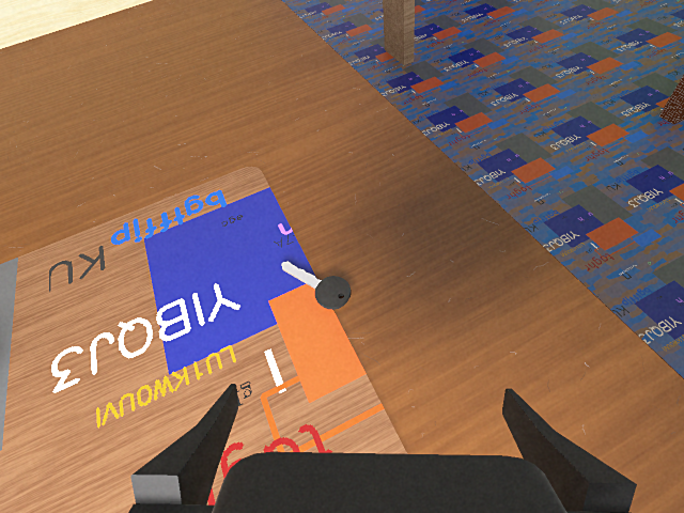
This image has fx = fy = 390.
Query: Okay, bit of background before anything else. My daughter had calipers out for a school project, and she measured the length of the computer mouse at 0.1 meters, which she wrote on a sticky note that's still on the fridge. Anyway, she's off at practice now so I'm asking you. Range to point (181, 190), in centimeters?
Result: Point (181, 190) has a depth from the camera of 33.8 centimetres.
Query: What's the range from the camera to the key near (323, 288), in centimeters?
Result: Along the camera's viewing axis, the key near (323, 288) is 25.7 centimetres out.
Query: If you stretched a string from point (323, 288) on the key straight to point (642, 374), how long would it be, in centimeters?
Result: Taking depth into account, point (323, 288) on the key and point (642, 374) are 18.2 centimetres apart.
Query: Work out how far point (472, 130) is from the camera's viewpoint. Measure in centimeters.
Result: The depth of point (472, 130) is 150 centimetres.
